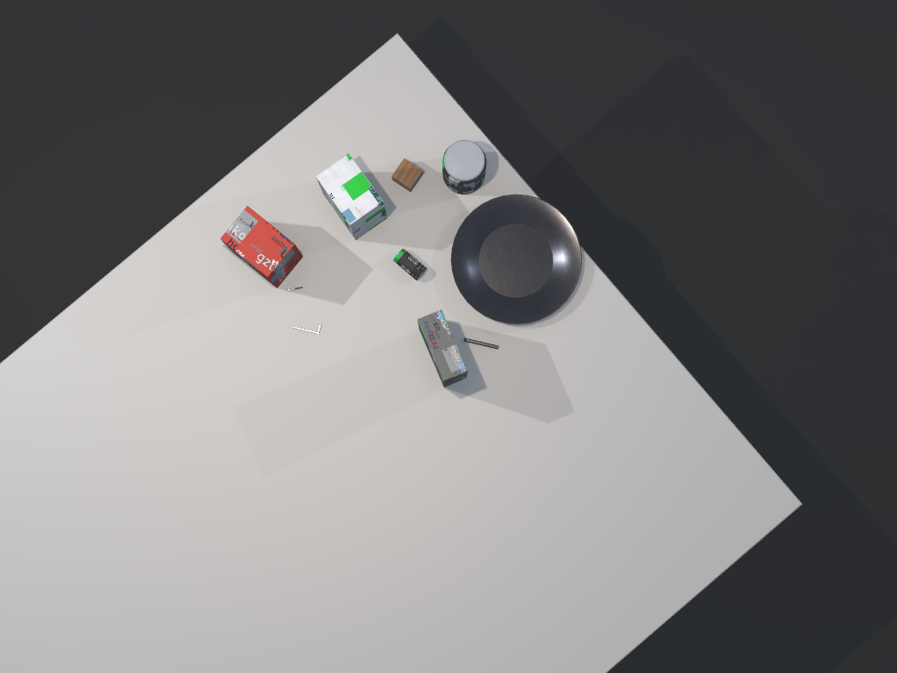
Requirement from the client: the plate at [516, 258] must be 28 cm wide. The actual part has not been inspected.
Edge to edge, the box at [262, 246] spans 7 cm.
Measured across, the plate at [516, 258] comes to 21 cm.
